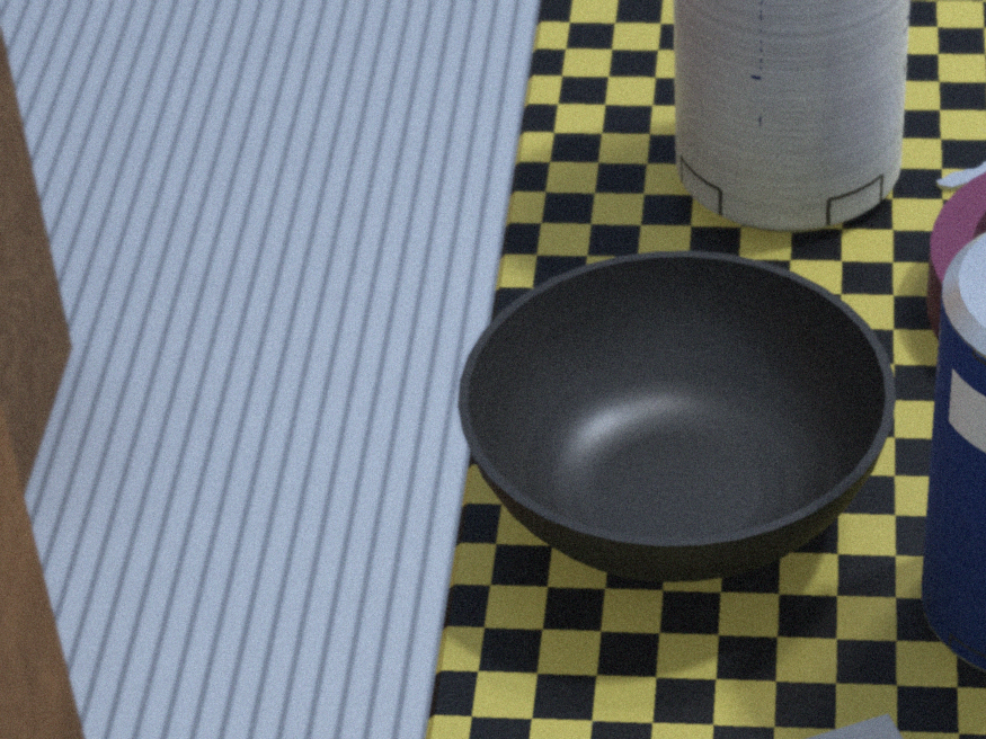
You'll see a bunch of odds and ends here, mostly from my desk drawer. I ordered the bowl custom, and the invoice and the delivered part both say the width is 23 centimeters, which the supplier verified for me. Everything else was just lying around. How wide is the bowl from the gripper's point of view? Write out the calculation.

Physical size ≈ 23.0 cm (your figure)
There's nothing to calculate: the width is 23.0 cm.
